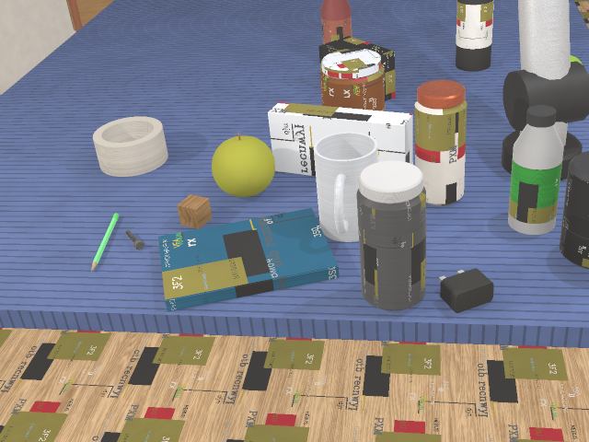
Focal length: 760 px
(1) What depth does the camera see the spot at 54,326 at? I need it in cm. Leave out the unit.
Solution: 84
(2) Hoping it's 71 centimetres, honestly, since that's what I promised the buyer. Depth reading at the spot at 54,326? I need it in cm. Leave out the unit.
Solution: 84
